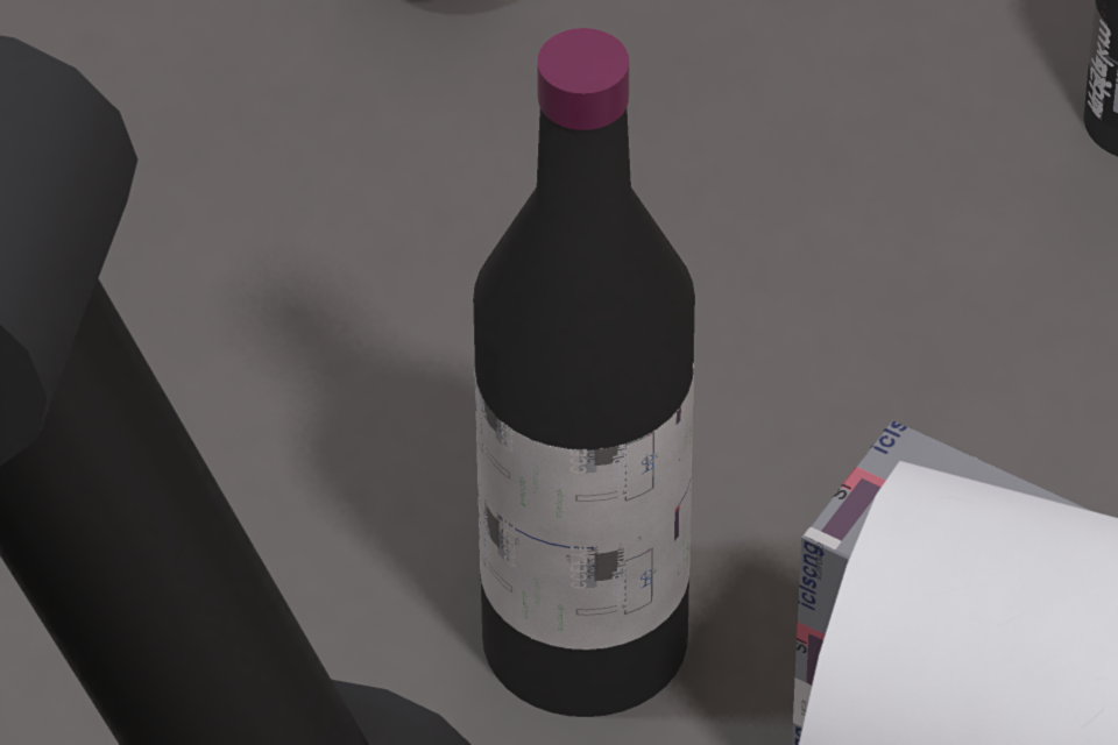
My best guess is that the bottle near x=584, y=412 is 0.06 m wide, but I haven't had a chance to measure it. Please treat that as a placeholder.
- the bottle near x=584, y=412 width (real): 0.07 m
